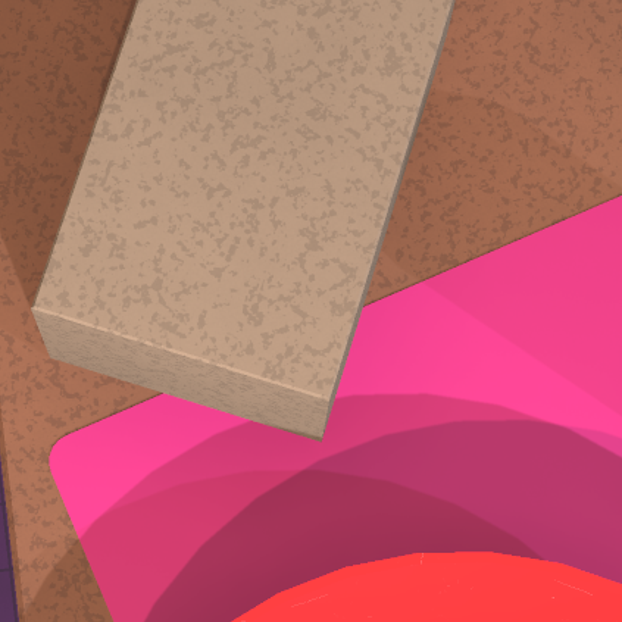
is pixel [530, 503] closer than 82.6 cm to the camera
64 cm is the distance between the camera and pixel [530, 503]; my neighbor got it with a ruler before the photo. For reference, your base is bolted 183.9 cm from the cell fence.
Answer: yes
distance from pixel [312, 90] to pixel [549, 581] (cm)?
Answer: 12.7 cm
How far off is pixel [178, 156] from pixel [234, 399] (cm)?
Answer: 6.4 cm
